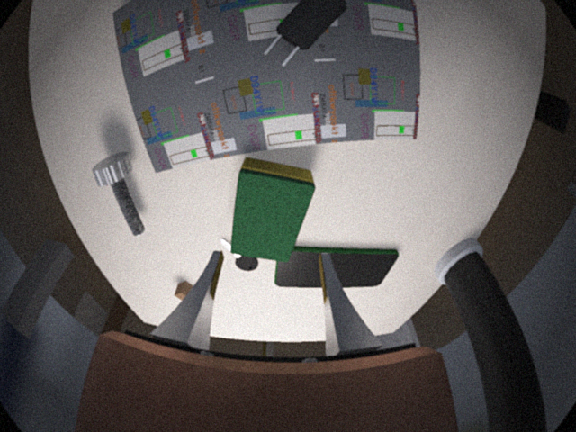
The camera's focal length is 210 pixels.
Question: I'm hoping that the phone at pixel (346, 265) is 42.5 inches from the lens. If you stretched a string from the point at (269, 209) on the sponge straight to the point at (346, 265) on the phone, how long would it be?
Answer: 5 inches

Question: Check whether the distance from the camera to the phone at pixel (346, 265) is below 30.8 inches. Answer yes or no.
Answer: Yes

